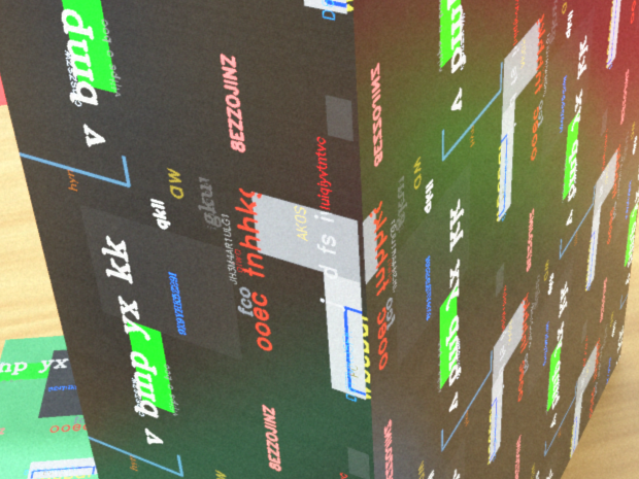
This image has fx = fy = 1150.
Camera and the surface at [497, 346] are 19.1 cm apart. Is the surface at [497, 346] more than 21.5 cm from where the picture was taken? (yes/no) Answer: No.
